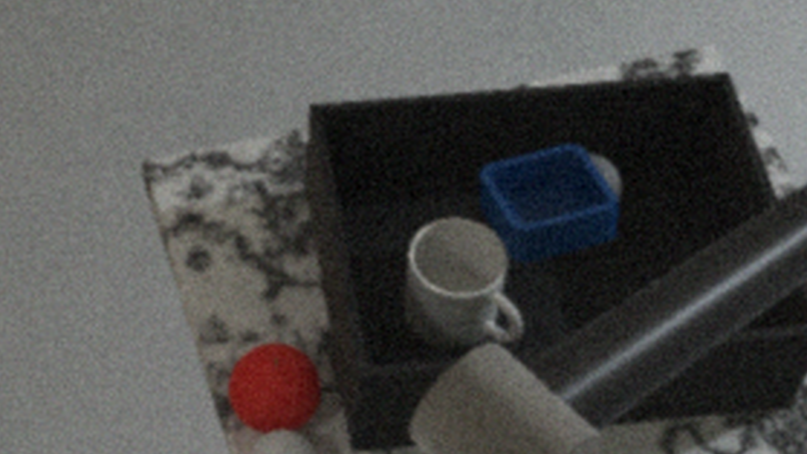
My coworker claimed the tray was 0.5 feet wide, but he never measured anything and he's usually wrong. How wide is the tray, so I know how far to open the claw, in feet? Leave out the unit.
0.4
